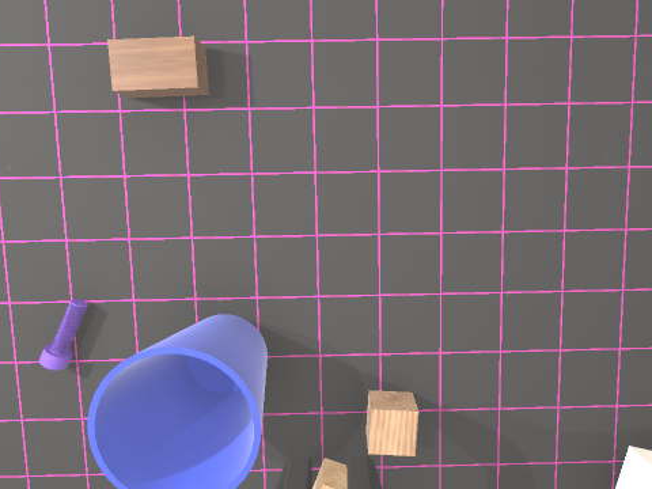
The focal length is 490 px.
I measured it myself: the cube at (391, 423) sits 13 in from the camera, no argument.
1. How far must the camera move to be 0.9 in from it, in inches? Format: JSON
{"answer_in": 12.1}
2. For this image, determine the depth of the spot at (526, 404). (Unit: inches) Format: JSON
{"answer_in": 14.1}
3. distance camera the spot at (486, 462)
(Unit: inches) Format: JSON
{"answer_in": 14.4}
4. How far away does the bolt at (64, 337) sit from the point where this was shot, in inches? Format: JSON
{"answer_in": 13.7}
